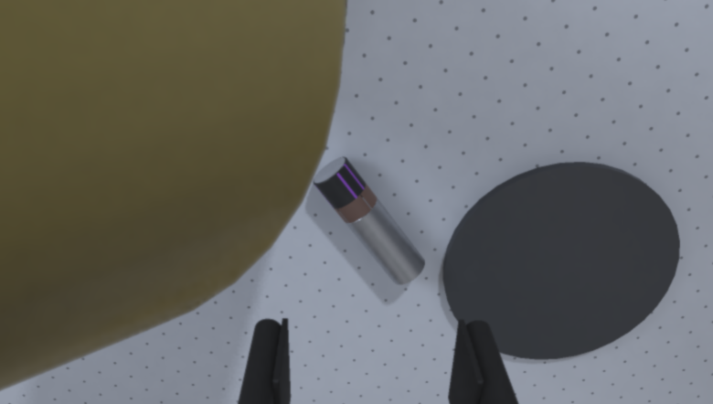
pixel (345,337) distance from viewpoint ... 22.5 centimeters.
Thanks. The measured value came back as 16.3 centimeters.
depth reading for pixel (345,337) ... 16.3 centimeters.
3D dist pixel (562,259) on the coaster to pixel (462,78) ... 5.8 centimeters.
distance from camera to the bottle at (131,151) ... 2 centimeters.
